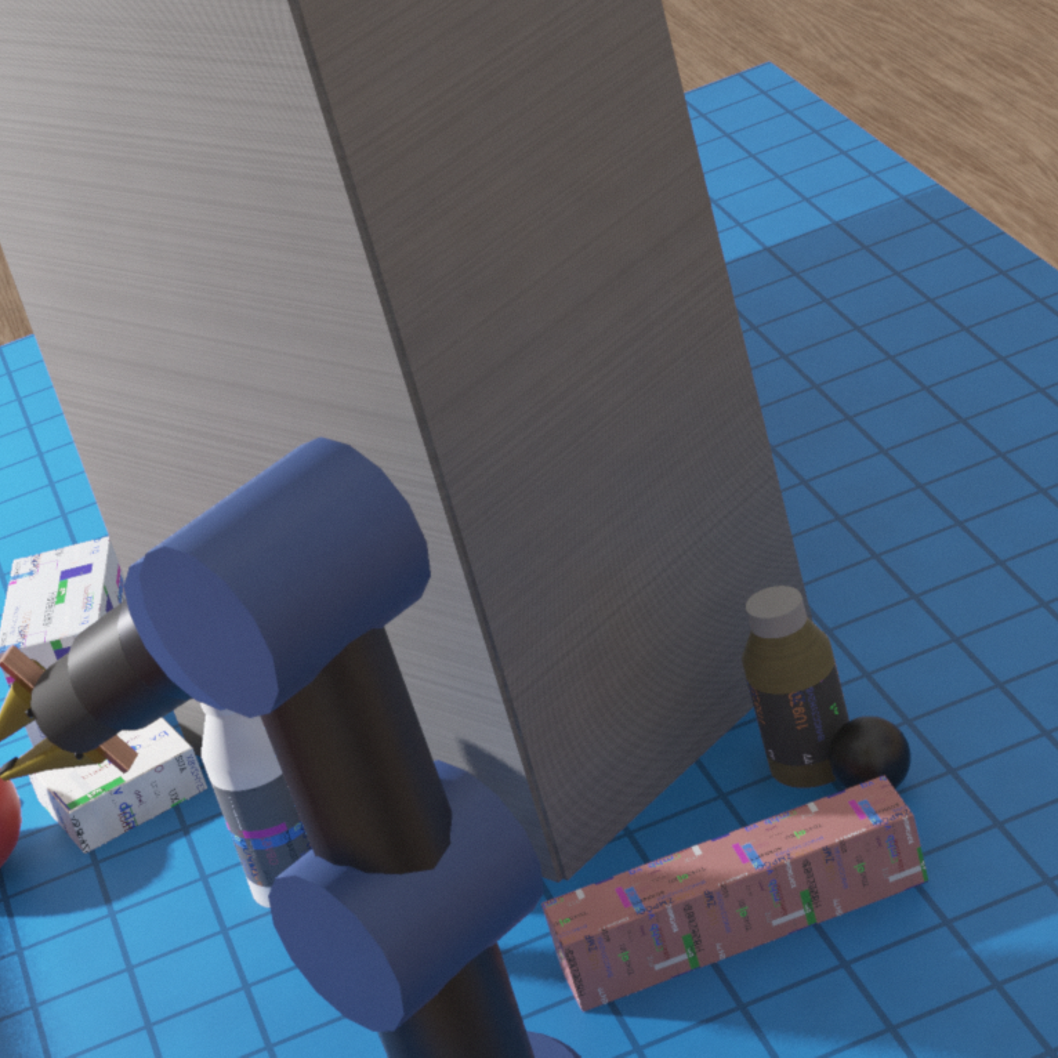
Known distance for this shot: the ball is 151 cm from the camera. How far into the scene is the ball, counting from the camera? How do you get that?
Distance from the camera = 151.0 cm (as stated)
Answer: 151.0 cm
